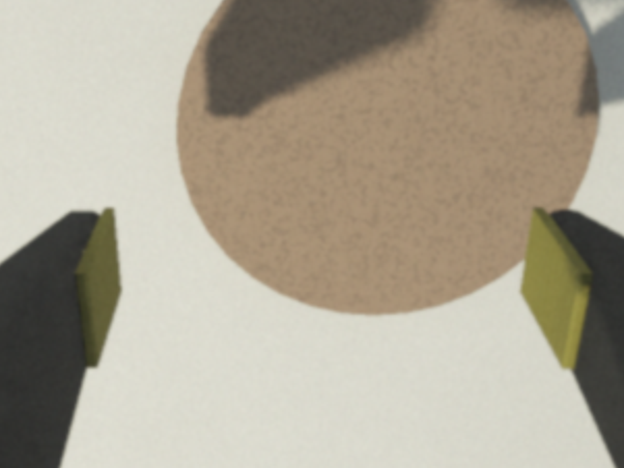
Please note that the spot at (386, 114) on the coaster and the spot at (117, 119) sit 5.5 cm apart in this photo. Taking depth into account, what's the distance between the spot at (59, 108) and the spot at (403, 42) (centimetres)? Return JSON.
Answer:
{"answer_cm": 7}
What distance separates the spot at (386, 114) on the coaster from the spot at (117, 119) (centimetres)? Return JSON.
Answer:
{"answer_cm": 5.5}
